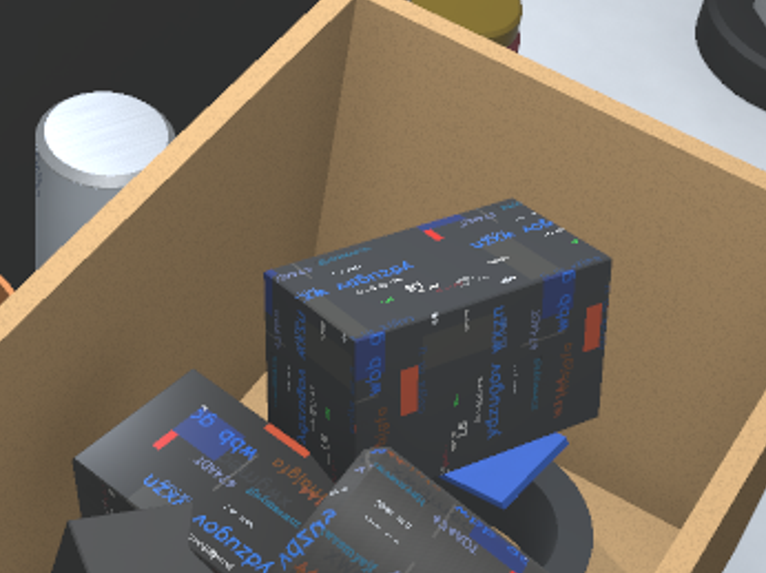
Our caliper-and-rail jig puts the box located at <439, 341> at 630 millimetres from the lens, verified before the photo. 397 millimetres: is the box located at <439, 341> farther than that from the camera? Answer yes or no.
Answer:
yes
